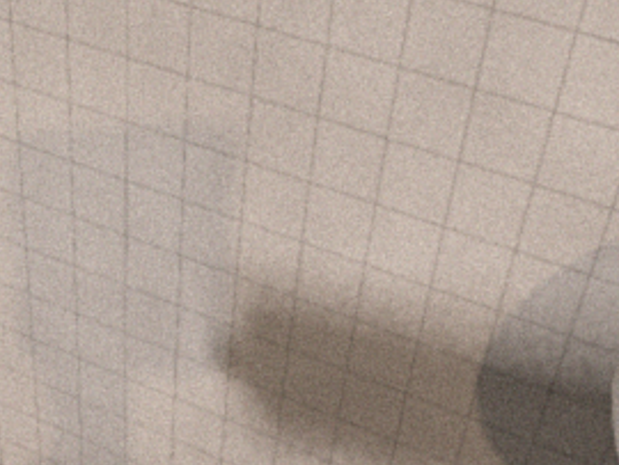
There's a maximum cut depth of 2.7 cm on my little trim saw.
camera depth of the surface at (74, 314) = 17 cm
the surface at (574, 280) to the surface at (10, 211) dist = 9.7 cm
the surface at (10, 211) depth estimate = 16.5 cm
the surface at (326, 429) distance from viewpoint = 15.6 cm
